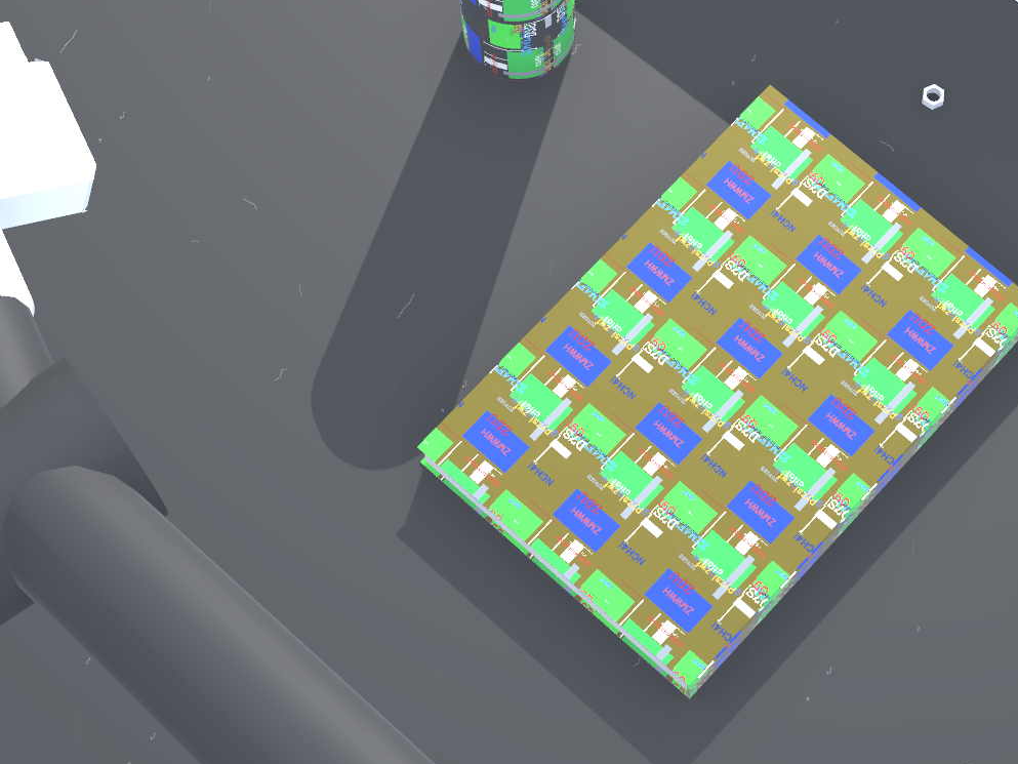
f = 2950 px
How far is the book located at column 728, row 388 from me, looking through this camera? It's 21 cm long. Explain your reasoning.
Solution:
Actual span = 21.0 cm, as given
Edge pixels: (550, 576), (902, 193)
Span in the image = √((902 − 550)² + (576 − 193)²) = 520 px
Depth = focal length × actual span / span in the image = 2950 × 21.0 / 520 = 119.1 cm
